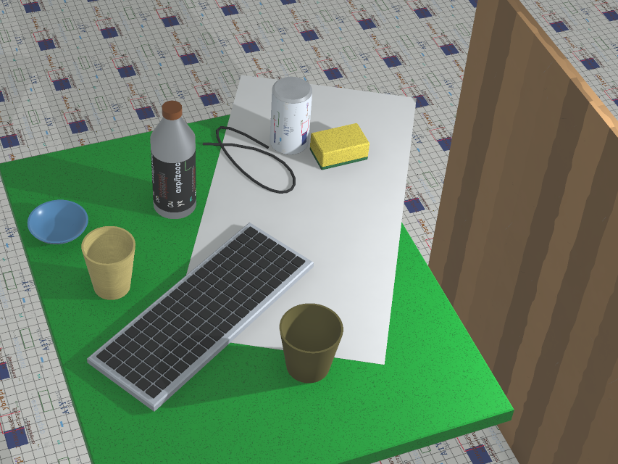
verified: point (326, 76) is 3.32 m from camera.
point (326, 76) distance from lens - 3.32 m.
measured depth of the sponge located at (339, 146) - 2.08 m.
